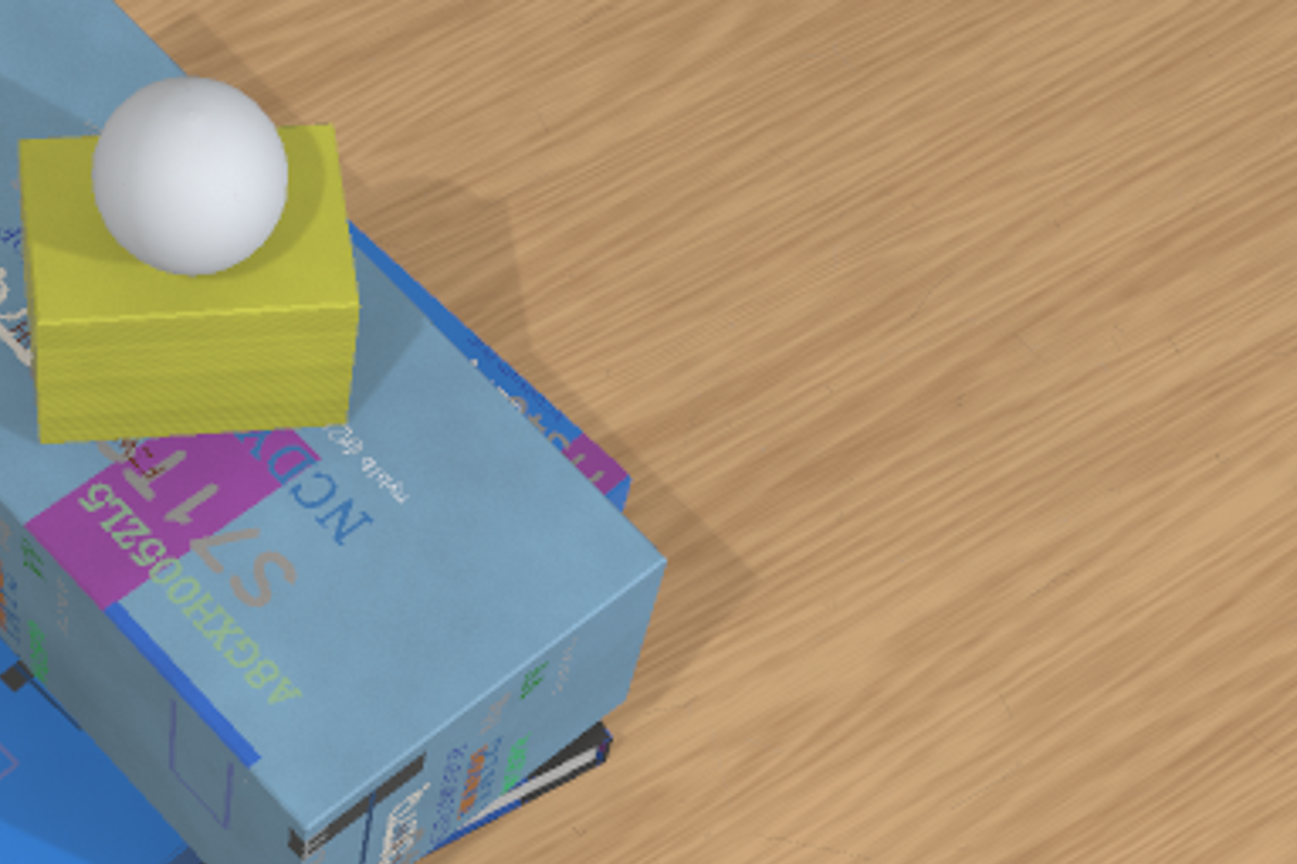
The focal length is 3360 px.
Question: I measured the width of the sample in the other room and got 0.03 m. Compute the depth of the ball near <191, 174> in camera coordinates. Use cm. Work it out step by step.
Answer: Physical size ≈ 4.2 cm
Opposite edges: (93, 174), (286, 174)
Size in pixels = 286 - 93 = 193 px
Depth = focal length * physical size / size in pixels = 3360 * 4.2 / 193 = 73.1 cm
